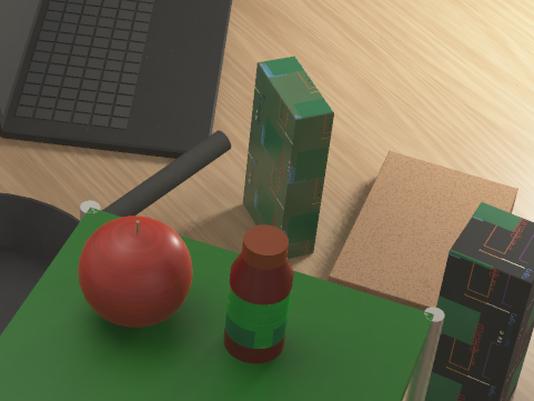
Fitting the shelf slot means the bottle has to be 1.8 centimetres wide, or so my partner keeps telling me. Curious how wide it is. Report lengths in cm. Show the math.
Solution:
Distance from the camera: about 104.0 cm
Edges: (229, 290), (290, 298)
Apparent size = sqrt((290 - 229)^2 + (298 - 290)^2) = 62 px
Focal length: about 1560 px
True size = distance from the camera * apparent size / focal length = 104.0 * 62 / 1560 = 4.1 cm
